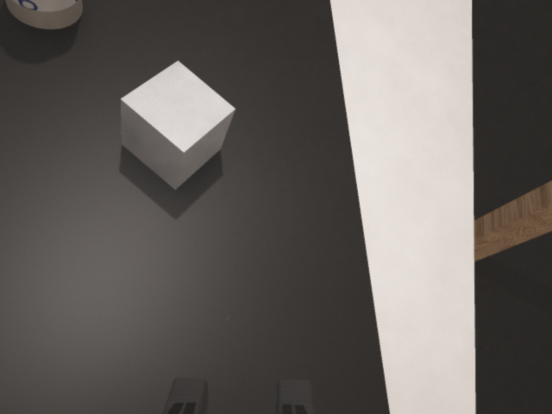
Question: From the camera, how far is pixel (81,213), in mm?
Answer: ~236 mm.

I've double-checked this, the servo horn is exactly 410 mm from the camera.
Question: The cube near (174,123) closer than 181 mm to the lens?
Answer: No.

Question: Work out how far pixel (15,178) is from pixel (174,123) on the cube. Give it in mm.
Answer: ~98 mm.

